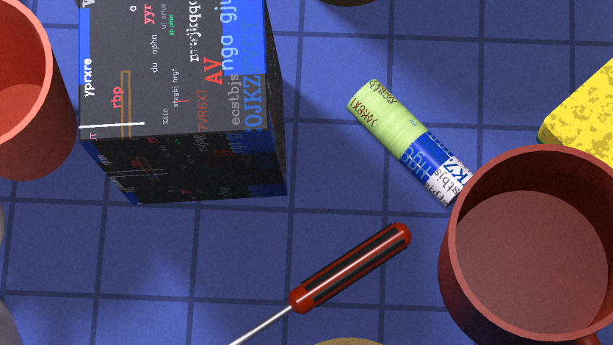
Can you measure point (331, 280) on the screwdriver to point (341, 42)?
Straight line: 125 millimeters.

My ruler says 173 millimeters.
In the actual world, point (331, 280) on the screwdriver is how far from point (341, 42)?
Straight line: 173 millimeters.

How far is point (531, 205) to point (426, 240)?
I get 75 millimeters.

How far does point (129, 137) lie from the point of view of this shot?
Depth: 671 millimeters.

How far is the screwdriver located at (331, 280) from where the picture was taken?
It's 790 millimeters away.

